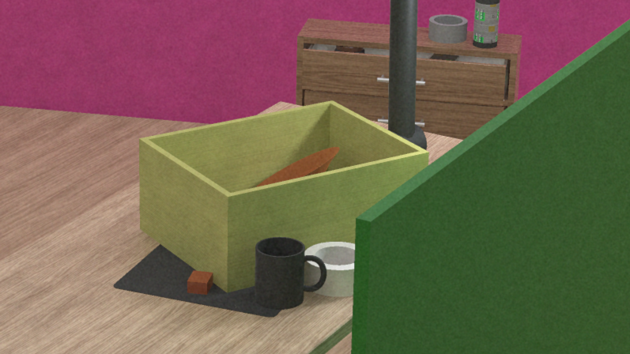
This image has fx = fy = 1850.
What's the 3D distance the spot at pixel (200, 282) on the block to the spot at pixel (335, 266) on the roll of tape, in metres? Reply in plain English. About 0.22 metres apart.
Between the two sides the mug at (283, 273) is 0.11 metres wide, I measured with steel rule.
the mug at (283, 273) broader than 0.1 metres yes
